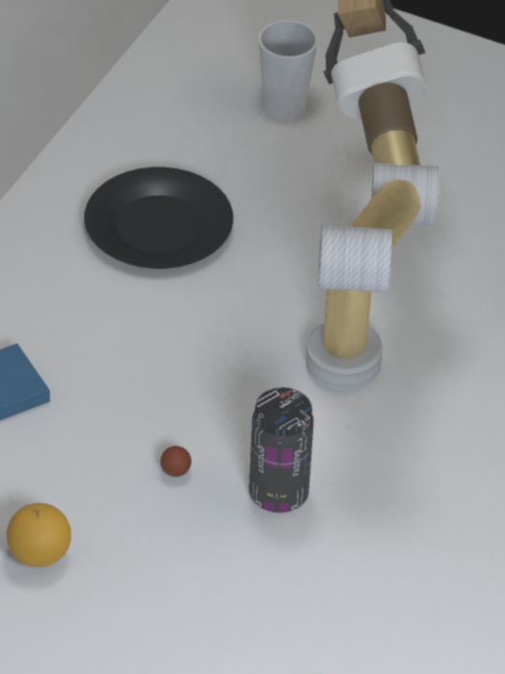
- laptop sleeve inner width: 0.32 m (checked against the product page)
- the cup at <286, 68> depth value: 3.14 m.
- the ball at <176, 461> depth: 2.78 m.
